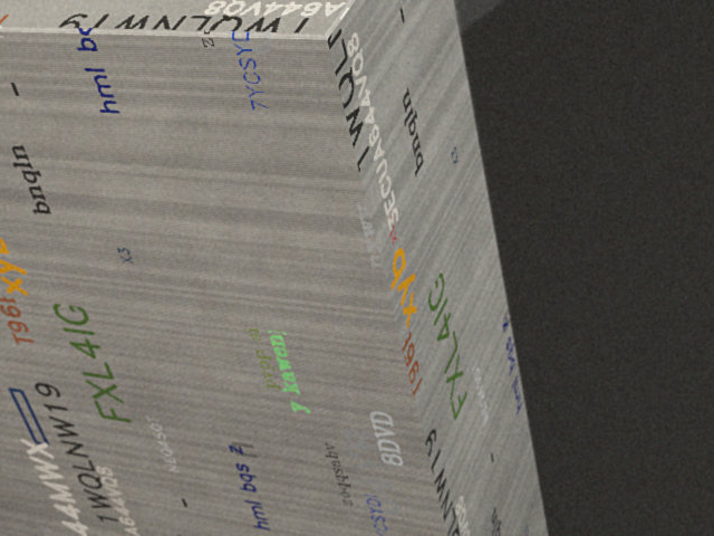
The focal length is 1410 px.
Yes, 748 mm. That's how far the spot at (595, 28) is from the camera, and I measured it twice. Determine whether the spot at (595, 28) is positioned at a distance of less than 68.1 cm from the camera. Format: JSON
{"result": false}

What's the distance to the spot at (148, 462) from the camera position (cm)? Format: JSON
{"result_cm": 41.8}

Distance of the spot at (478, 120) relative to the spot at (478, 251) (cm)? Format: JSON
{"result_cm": 32.5}

